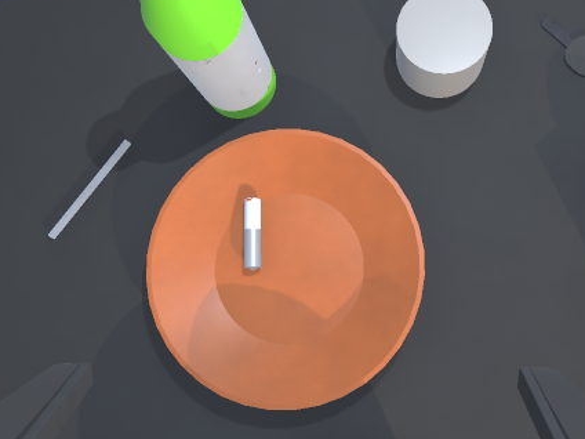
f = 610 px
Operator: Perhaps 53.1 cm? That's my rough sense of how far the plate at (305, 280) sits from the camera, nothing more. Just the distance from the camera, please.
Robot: I'd say 39 cm.
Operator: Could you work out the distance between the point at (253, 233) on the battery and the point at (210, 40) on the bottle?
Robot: About 12.5 cm.
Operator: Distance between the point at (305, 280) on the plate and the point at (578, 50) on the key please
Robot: Straight line: 23.1 cm.
